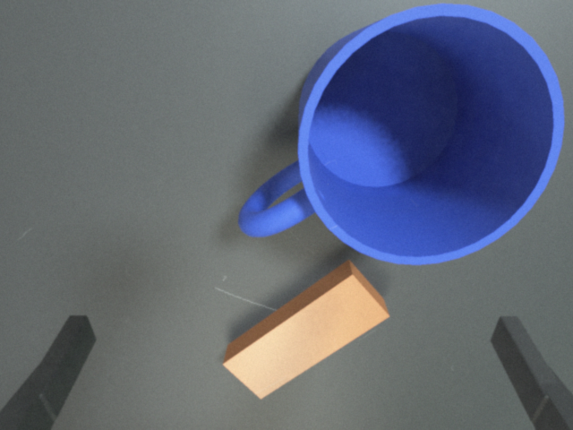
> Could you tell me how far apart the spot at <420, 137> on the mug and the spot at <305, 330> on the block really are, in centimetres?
Approximately 12.3 centimeters
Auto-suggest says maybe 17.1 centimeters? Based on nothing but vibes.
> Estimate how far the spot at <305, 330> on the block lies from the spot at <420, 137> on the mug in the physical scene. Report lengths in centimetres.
Approximately 12.3 centimeters
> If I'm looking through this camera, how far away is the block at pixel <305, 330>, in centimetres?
Approximately 23.5 centimeters
